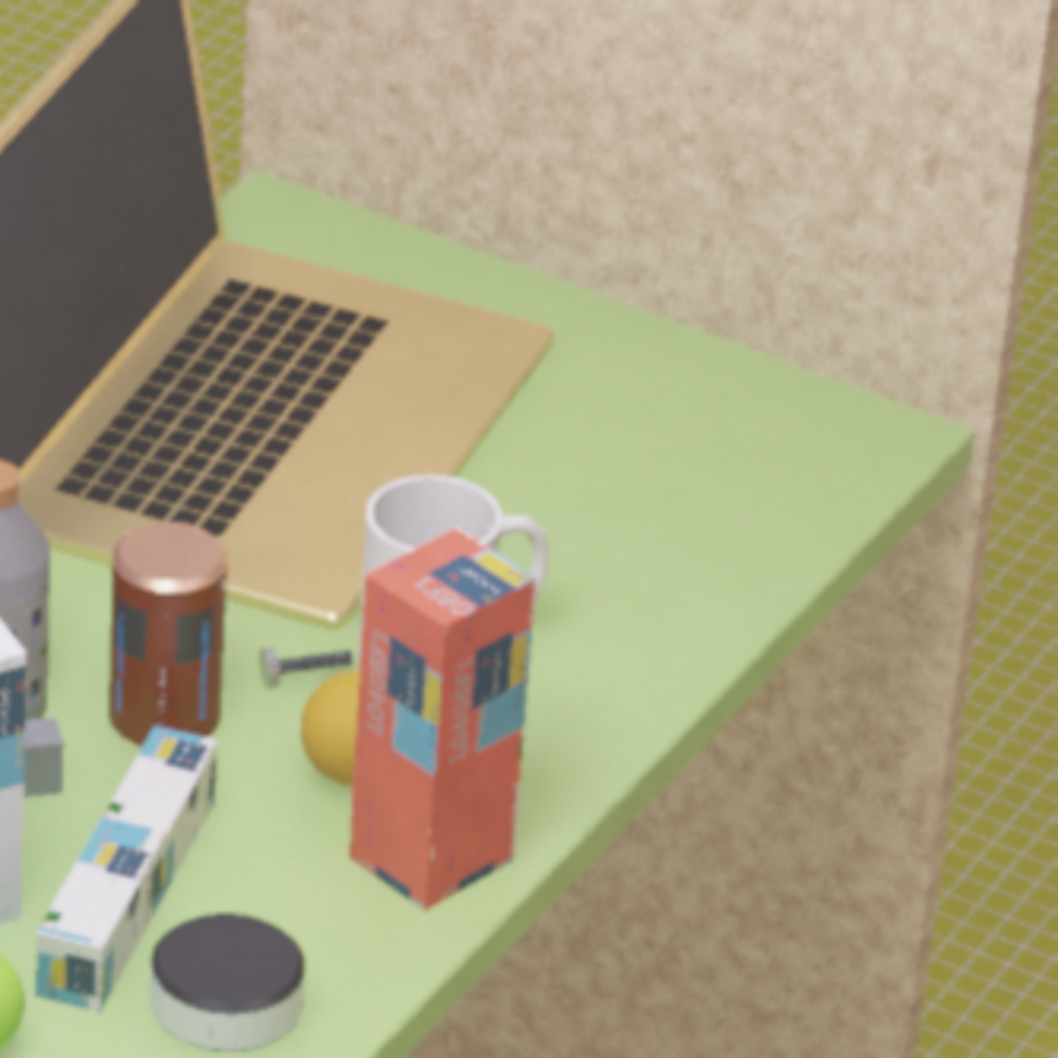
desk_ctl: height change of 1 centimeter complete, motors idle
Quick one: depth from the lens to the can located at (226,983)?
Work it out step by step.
True span ≈ 8.2 cm
Opposite edges: (150, 981), (302, 981)
Span in the image = 302 - 150 = 152 px
Focal length ≈ 5880 px
Depth = focal length * true span / span in the image = 5880 * 8.2 / 152 = 317.2 cm
